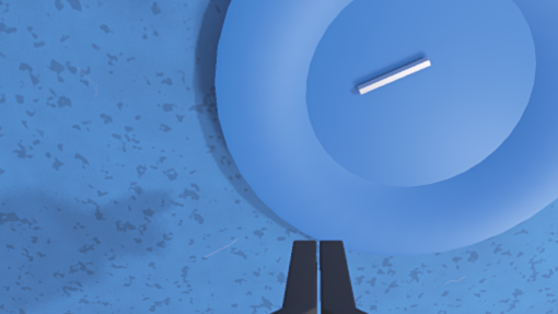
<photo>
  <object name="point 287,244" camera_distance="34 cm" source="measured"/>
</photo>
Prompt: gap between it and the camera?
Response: 34 cm.

